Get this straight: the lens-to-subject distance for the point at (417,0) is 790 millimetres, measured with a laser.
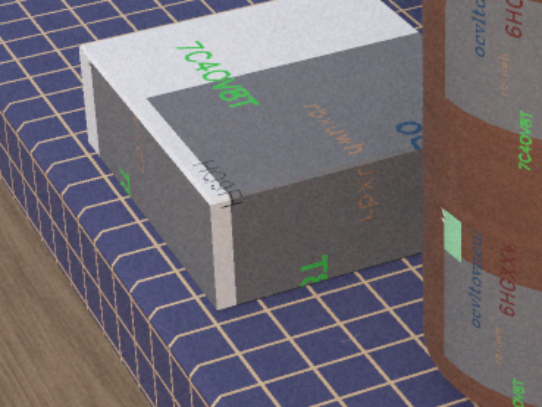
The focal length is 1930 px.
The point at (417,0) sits 790 millimetres from the camera.
